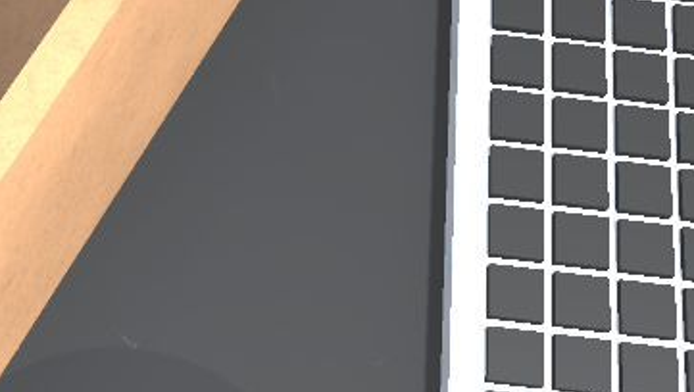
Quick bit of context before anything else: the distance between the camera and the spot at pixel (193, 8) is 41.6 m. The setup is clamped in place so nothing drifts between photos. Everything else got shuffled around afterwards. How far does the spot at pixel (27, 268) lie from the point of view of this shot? 38.1cm
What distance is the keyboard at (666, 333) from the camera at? 44.2cm
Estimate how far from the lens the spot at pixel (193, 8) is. About 41.6cm, going by the photo. Is 41.6 m a typo?
